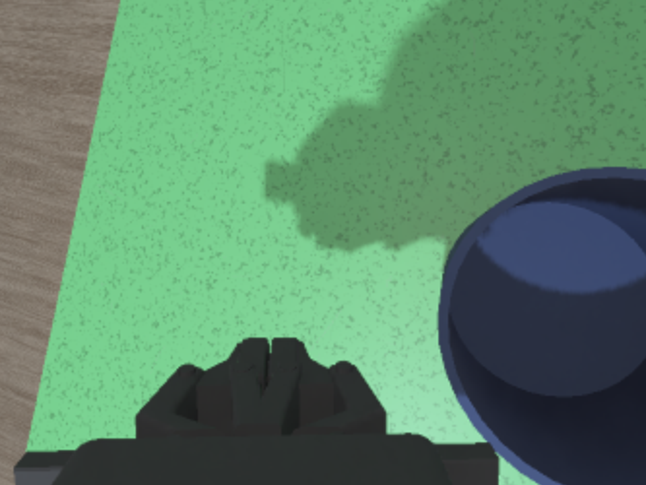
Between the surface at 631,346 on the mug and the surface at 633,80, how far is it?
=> Just about 11.4 cm.
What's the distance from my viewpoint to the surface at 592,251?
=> Somewhere near 20.8 cm.
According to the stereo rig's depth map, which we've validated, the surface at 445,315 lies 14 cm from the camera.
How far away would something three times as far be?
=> Going by the figure you gave, it's 42 cm.
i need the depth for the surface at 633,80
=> 20.6 cm from the camera.
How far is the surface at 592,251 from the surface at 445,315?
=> 10.7 cm
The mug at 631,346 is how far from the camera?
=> That's 20.5 cm.
